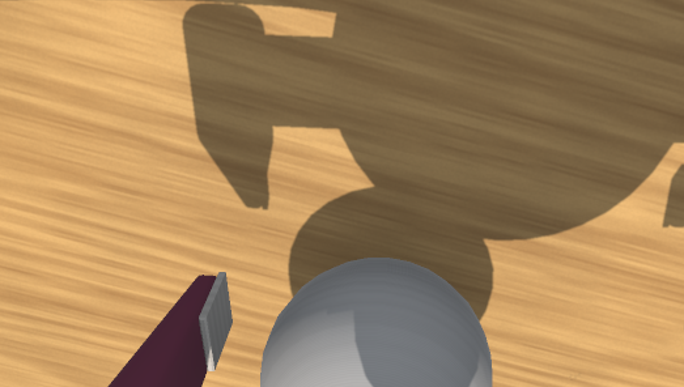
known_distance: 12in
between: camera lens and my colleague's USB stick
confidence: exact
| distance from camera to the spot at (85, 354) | 9.2in |
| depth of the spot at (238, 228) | 7.9in |
